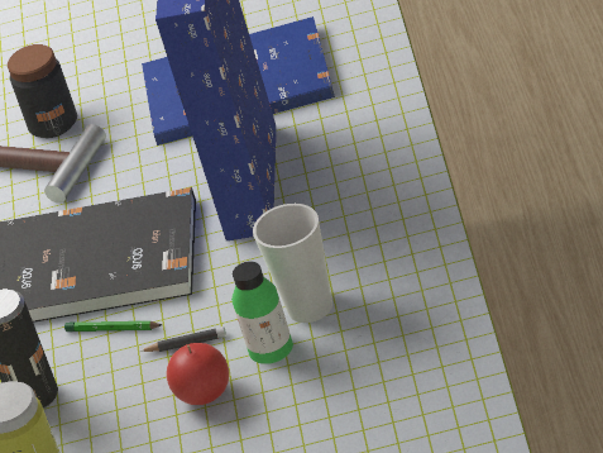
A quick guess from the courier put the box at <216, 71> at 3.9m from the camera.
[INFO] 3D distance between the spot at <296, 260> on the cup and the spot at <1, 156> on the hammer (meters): 0.52
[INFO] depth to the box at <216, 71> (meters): 2.88
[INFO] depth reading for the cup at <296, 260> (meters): 2.83
